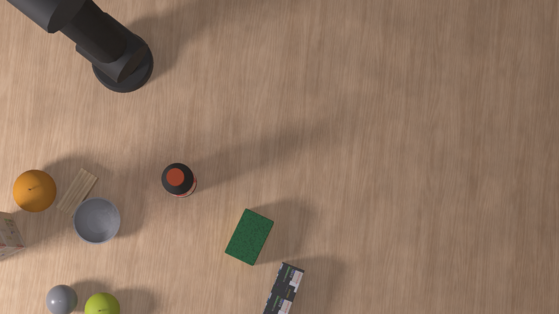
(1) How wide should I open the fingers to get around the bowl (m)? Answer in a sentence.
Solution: The bowl has a width of 0.09 m.
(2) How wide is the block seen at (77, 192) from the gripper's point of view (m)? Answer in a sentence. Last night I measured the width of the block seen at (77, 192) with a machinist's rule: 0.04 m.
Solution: The block seen at (77, 192) has a width of 0.04 m.
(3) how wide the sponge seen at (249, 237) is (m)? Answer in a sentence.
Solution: Edge to edge, the sponge seen at (249, 237) spans 0.06 m.
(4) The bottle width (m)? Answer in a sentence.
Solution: Width-wise, the bottle comes in at 0.06 m.
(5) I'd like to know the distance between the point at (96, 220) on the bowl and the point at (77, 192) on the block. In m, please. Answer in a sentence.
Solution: Measured in 3D, the distance from the point at (96, 220) on the bowl to the point at (77, 192) on the block is 0.07 m.
